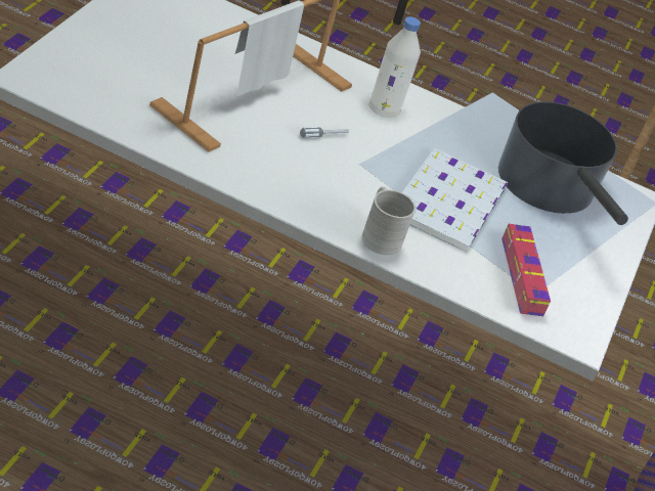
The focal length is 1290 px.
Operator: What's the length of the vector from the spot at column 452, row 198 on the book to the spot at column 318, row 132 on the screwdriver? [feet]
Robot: About 0.9 ft.
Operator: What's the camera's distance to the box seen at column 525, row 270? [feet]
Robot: About 7.3 ft.
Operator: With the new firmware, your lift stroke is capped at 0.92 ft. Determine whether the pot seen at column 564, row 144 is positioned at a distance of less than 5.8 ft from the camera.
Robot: No.
